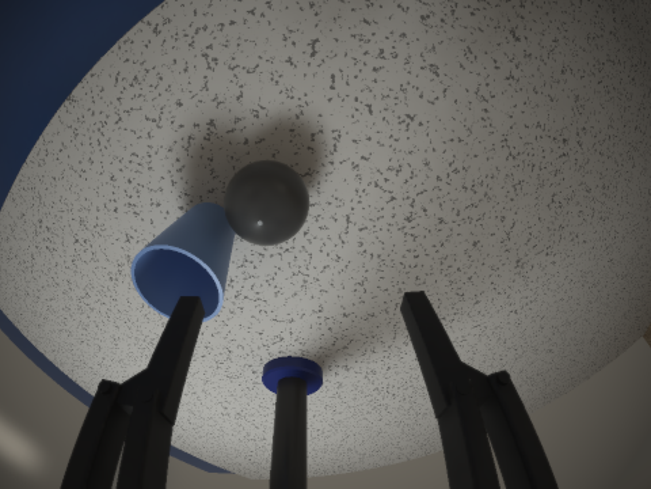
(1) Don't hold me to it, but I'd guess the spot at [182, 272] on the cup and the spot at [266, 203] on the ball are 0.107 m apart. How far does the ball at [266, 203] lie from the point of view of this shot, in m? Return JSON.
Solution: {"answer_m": 0.183}
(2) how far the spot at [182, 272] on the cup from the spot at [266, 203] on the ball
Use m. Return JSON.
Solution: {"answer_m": 0.115}
